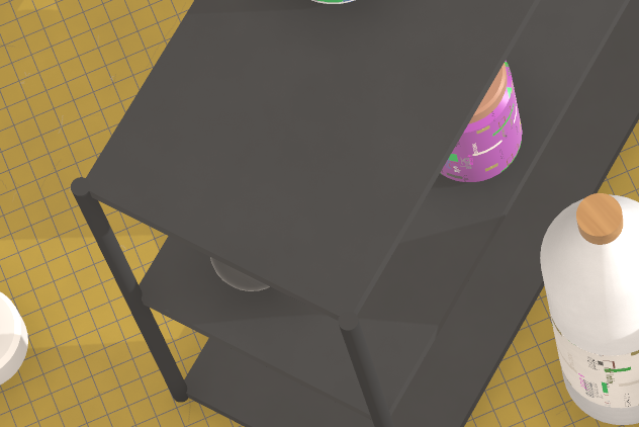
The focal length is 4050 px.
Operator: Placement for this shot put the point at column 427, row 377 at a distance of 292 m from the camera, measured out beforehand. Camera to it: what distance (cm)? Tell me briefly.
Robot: About 292cm, going by the photo. Is 292 m a typo?
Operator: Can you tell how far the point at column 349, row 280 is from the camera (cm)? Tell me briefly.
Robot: Looks like 252cm.
